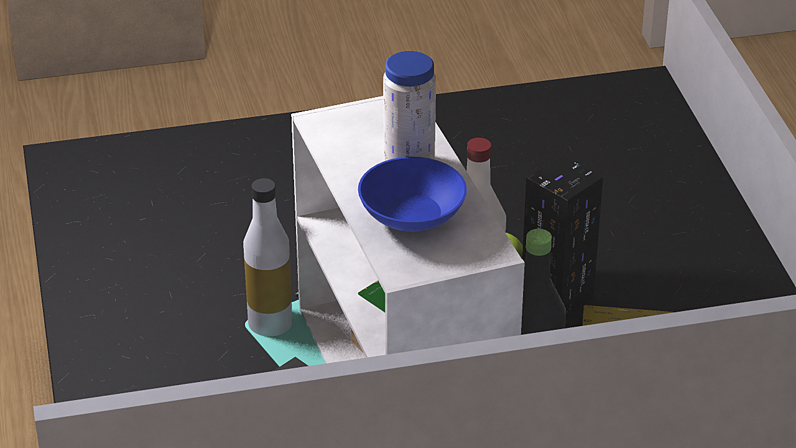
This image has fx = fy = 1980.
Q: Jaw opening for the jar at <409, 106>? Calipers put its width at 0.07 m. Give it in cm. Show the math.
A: Actual size = 7.0 cm, as given
No estimate is needed, so the answer is 7.0 cm.
